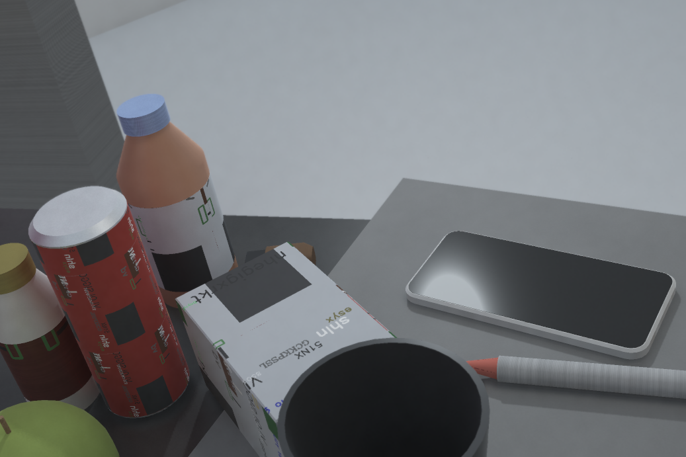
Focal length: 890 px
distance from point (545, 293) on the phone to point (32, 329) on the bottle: 29.7 cm
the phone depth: 53.2 cm
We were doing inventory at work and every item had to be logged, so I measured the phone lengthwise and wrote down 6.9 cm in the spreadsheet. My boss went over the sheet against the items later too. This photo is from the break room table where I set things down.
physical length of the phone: 6.9 cm
